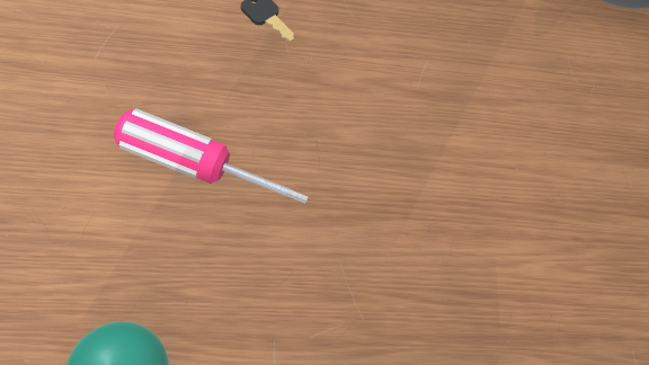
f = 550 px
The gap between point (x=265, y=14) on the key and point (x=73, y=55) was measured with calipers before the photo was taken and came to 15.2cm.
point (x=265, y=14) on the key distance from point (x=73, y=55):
15.2cm
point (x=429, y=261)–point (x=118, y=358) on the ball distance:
21.5cm
